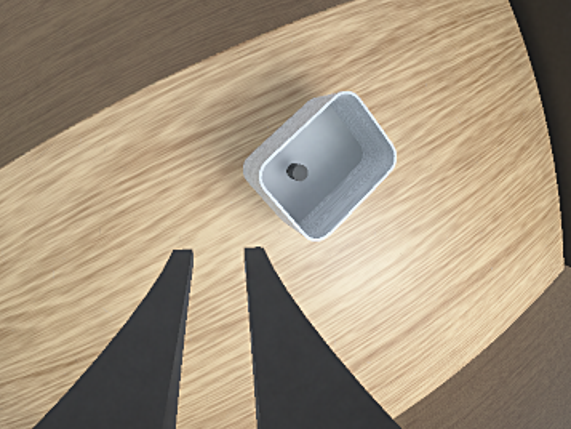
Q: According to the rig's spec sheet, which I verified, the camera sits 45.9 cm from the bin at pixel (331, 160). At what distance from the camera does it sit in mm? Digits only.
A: 459
